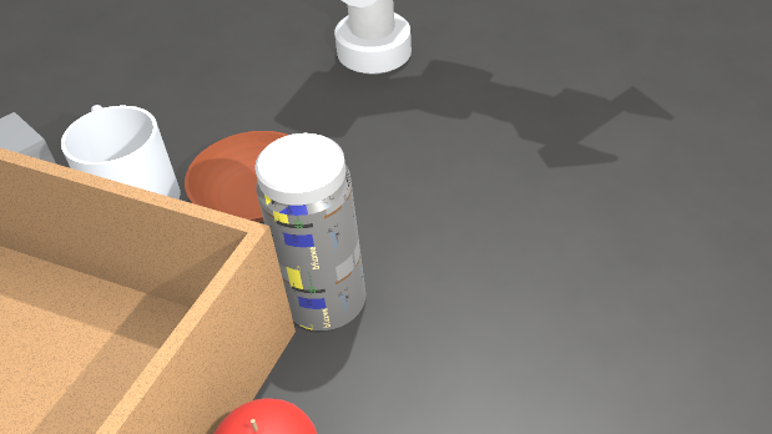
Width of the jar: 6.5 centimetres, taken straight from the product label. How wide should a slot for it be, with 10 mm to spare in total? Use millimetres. 75
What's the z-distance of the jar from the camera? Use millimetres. 599
